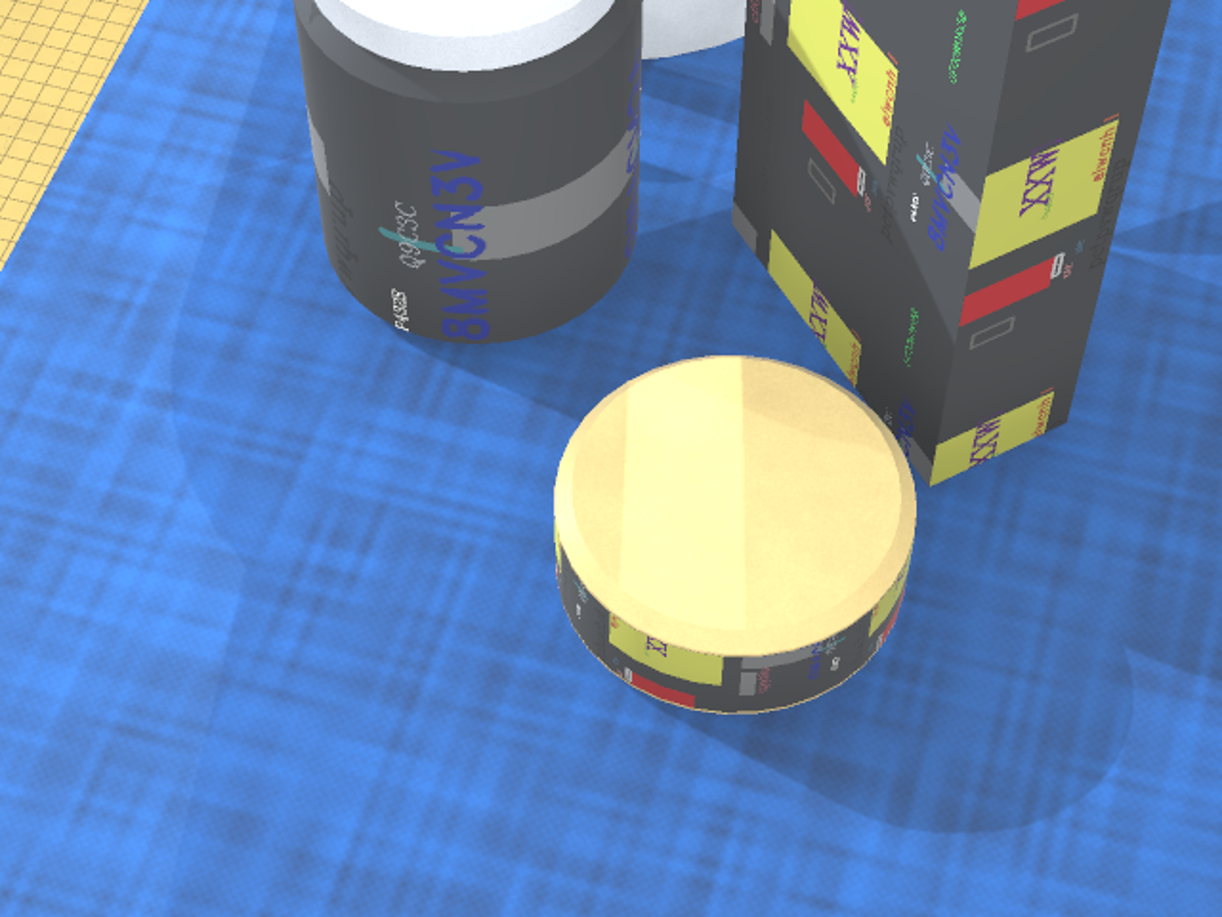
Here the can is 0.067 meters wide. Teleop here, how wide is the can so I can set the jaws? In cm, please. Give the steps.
Actual size = 6.7 cm (as stated)
So the width is 6.7 cm.
